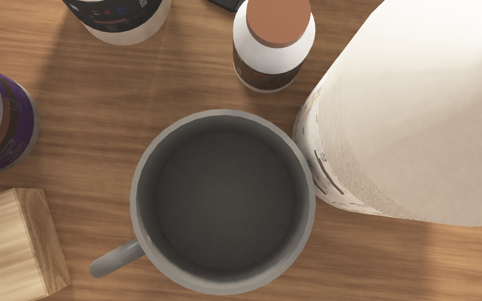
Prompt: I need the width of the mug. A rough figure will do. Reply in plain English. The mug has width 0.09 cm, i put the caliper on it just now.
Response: About 0.09 m, going by the photo. Is 0.09 cm a typo?

